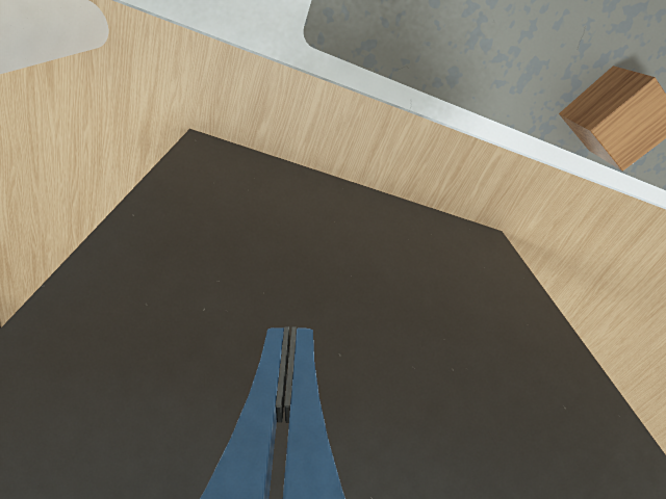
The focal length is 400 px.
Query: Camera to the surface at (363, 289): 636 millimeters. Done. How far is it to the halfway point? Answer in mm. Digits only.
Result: 318
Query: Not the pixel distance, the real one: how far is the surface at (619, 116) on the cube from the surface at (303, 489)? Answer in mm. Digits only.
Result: 286
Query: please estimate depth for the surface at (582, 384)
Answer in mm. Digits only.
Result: 633
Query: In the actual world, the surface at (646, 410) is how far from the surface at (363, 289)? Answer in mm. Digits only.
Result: 1567
